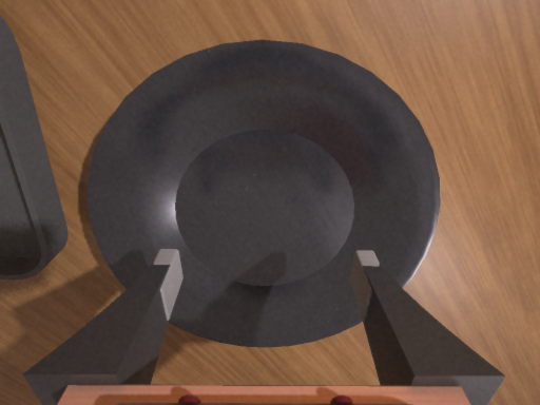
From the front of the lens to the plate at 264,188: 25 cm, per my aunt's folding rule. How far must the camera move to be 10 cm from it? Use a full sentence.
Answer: Going by the figure you gave, it's 15 cm.
